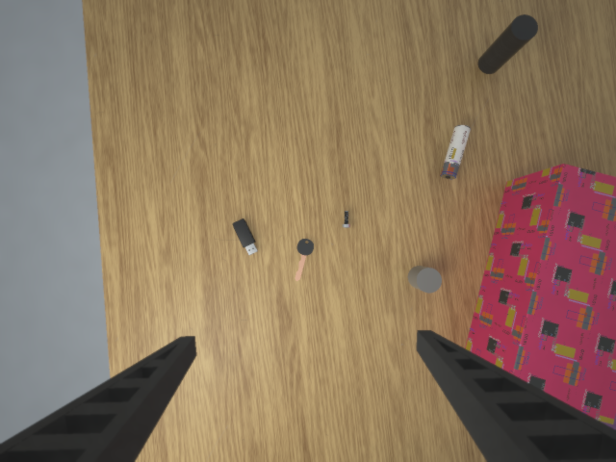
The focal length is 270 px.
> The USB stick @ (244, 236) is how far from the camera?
0.35 meters
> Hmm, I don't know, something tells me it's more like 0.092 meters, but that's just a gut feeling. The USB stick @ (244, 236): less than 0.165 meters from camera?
no
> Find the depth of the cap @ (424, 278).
0.321 meters
